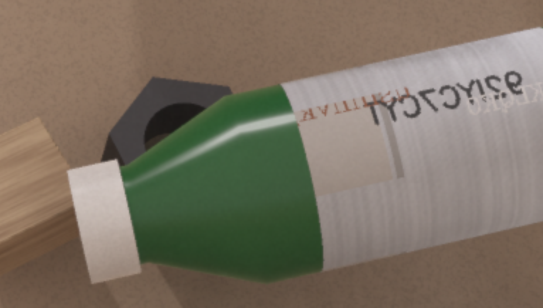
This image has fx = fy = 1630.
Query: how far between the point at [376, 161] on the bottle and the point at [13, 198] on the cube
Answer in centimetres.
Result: 9.9
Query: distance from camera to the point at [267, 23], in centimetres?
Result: 50.2
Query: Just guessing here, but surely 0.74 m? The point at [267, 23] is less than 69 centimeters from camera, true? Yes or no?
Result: yes
